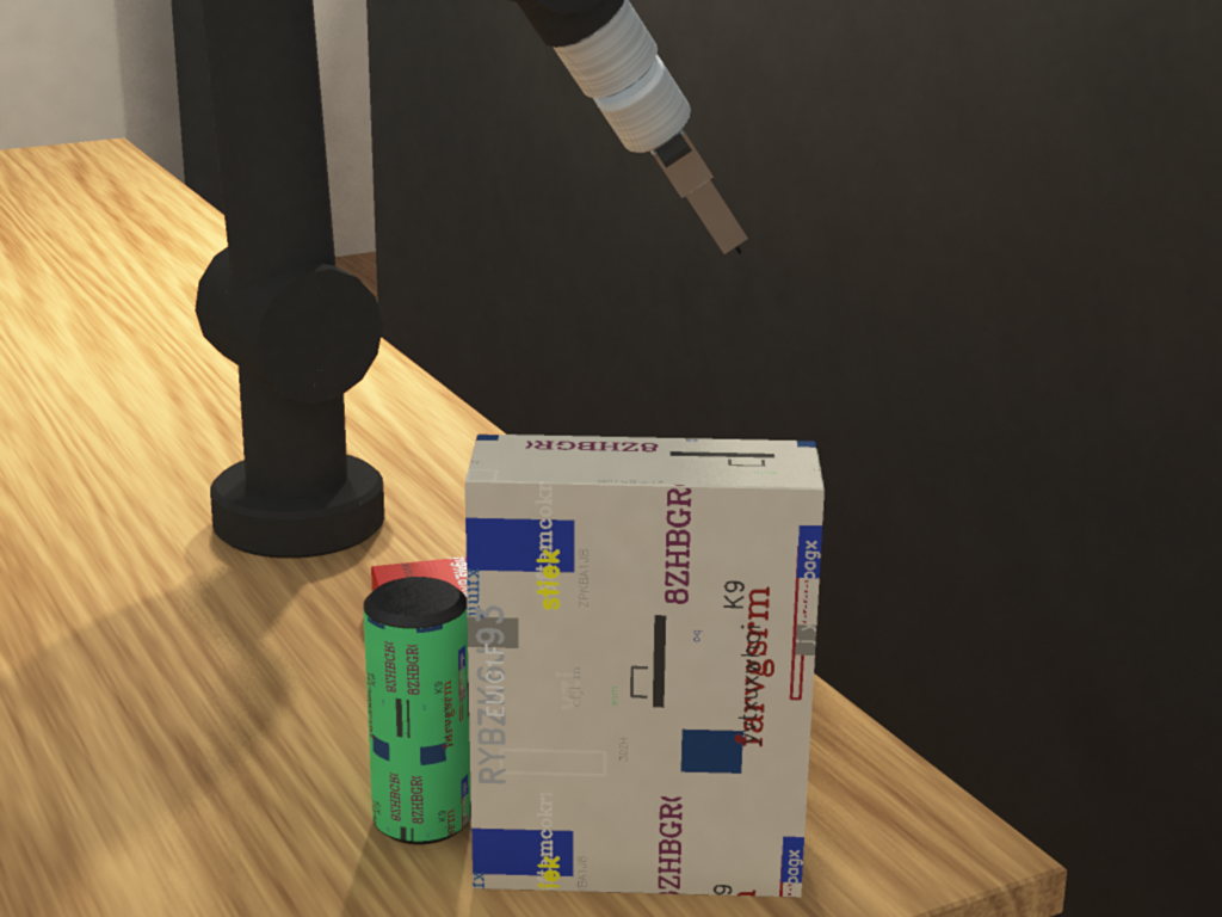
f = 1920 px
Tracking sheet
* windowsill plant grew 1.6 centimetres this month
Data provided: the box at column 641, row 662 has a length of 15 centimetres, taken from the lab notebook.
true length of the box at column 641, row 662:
15 centimetres.
